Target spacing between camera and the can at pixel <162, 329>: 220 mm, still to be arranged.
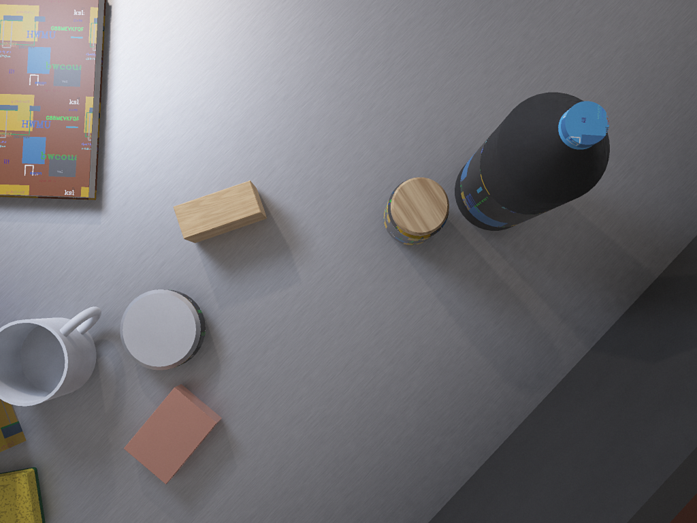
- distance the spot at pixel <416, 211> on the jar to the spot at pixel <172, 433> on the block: 344 mm
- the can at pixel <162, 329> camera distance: 756 mm
